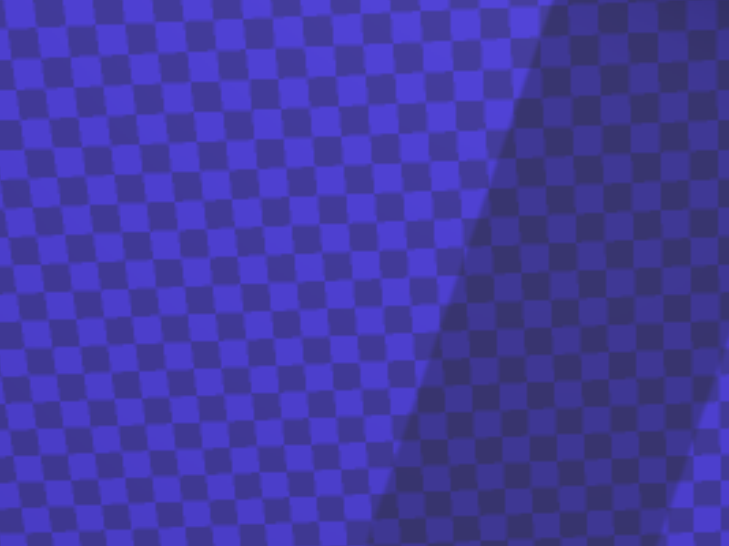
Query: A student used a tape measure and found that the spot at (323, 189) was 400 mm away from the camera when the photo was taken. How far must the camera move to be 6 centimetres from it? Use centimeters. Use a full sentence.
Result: Going by the figure you gave, it's 34 centimetres.
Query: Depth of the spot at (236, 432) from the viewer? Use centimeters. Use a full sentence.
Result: Seen from the camera, the spot at (236, 432) lies at a depth of 41.5 centimetres.
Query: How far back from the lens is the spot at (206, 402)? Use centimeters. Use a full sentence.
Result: The spot at (206, 402) sits 41.5 centimetres from the camera.
